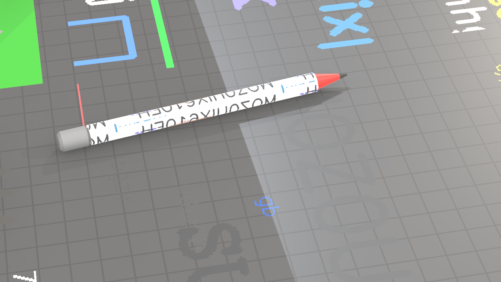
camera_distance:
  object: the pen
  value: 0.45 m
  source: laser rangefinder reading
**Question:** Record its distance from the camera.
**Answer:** 0.45 m

